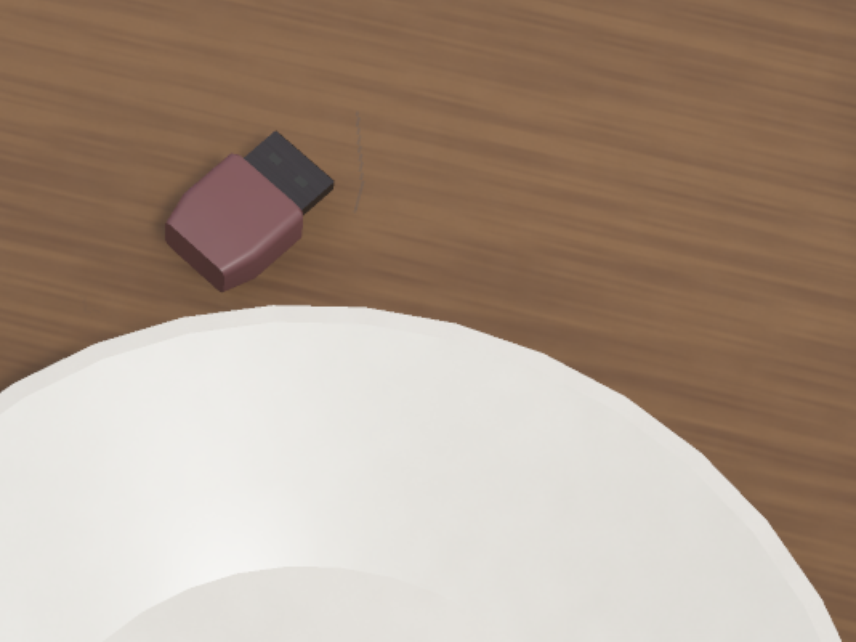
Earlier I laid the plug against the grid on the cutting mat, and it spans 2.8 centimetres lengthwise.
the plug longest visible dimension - 2.8 centimetres
